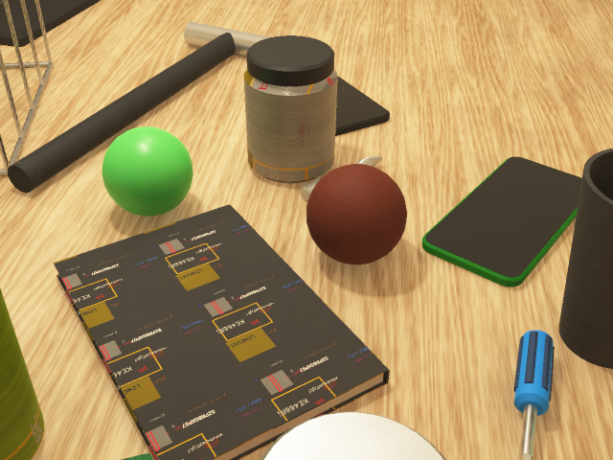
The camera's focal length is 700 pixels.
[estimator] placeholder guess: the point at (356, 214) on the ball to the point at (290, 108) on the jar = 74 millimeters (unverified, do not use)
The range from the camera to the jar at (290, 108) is 527 millimeters.
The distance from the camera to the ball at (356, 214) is 444 millimeters.
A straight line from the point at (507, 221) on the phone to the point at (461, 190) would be 60 millimeters long.
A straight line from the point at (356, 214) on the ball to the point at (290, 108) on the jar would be 124 millimeters long.
